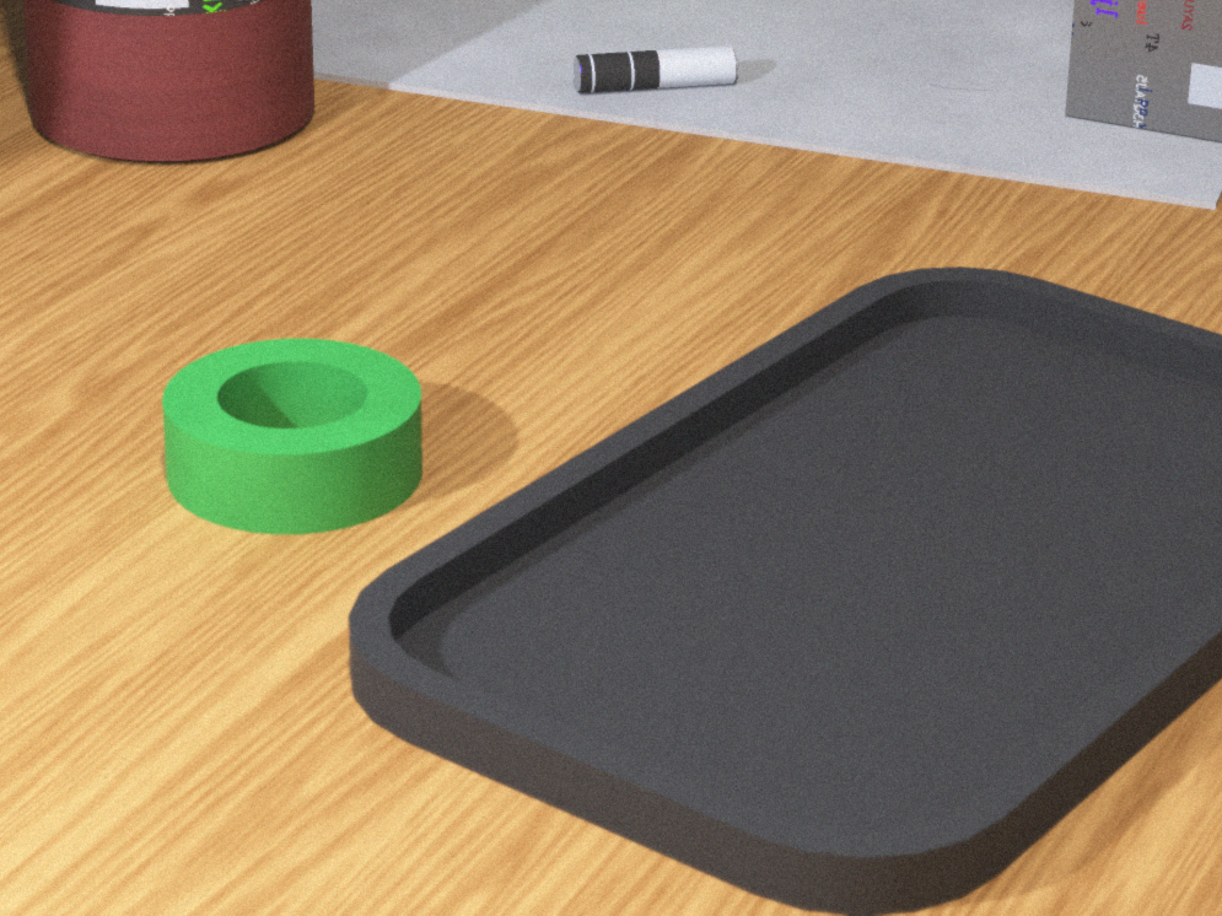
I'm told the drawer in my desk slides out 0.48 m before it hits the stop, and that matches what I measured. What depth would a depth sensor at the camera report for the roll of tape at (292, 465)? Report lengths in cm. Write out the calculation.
True size ≈ 5.4 cm
Edges: (165, 441), (421, 431)
Size in the image = √((421 - 165)² + (441 - 431)²) = 256 px
Focal length ≈ 3320 px
Depth = focal length · true size / size in the image = 3320 · 5.4 / 256 = 70.0 cm
